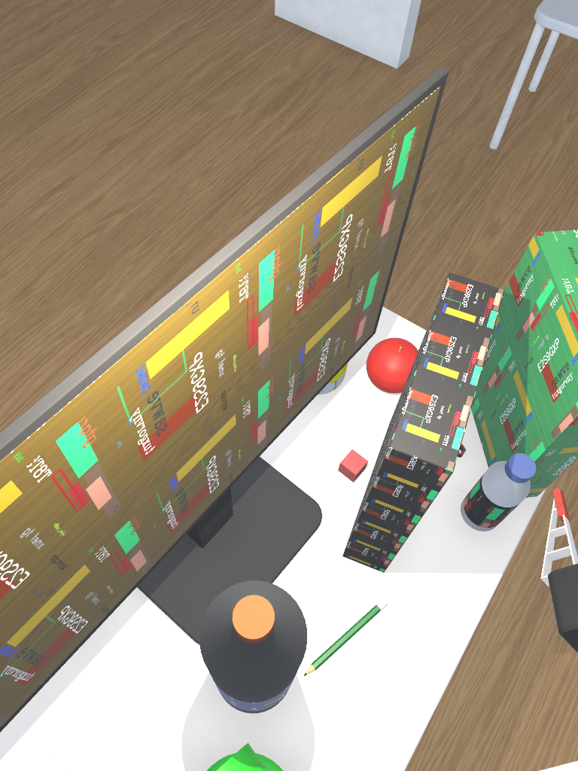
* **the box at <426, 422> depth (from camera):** 21 inches
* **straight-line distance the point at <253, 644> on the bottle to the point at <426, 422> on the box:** 9 inches
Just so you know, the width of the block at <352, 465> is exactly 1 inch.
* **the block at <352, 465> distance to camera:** 30 inches
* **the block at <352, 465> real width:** 1 inch
